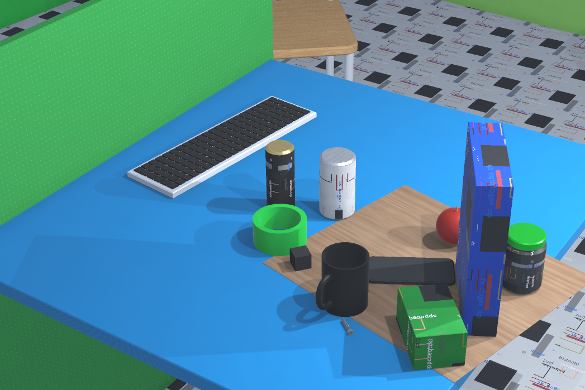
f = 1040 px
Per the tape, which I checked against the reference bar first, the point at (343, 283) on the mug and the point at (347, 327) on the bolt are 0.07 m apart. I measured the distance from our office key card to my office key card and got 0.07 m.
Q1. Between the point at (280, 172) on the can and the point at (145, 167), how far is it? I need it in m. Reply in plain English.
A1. Straight-line distance, the point at (280, 172) on the can to the point at (145, 167): 0.32 m.

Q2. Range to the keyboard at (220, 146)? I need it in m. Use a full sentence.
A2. In camera coordinates, the keyboard at (220, 146) has a depth of 2.12 m.

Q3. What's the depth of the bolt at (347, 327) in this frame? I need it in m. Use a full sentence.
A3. The bolt at (347, 327) has a depth from the camera of 1.64 m.

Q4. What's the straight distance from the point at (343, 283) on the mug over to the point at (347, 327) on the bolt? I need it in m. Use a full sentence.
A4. The distance from the point at (343, 283) on the mug to the point at (347, 327) on the bolt is 0.07 m.

